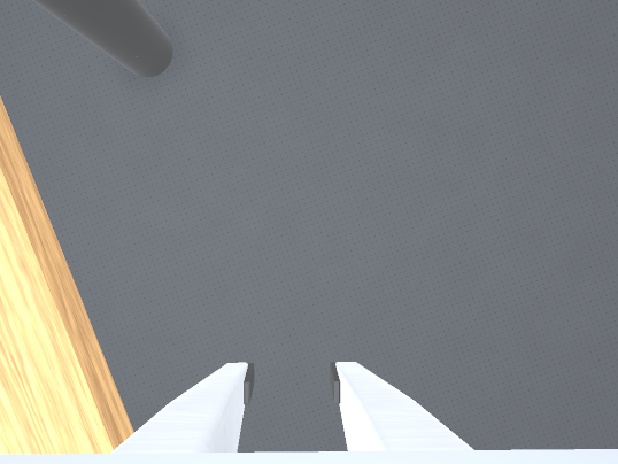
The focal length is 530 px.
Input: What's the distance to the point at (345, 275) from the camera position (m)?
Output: That's 0.941m.
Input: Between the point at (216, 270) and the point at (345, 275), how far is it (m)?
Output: They're about 0.228m apart.
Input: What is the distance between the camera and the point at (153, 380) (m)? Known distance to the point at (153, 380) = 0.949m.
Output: Based on your figure, 0.949m.
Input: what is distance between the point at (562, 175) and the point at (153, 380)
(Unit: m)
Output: I get 0.806m.
